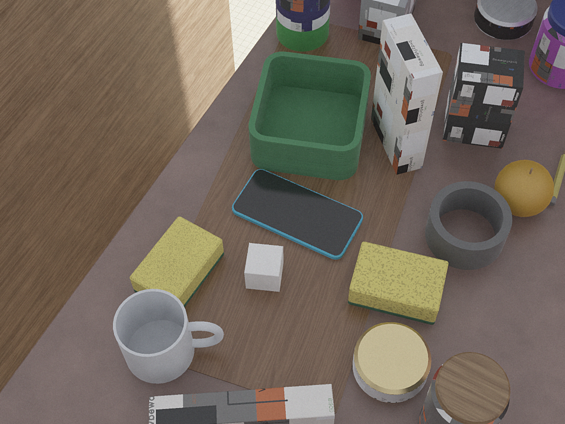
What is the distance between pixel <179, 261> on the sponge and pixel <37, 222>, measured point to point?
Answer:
around 59.4 centimetres
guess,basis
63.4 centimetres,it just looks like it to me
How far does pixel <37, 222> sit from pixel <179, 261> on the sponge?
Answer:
around 59.4 centimetres
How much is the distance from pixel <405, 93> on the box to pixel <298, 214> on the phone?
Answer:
around 20.2 centimetres
